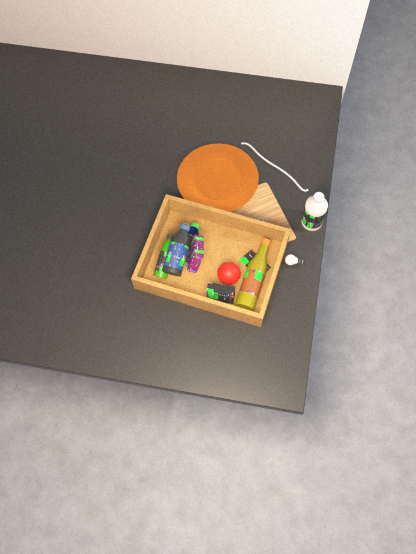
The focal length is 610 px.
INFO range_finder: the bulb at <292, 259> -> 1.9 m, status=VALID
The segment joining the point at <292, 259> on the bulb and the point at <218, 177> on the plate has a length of 0.4 m.
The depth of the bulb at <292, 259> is 1.9 m.
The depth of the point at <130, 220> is 2 m.
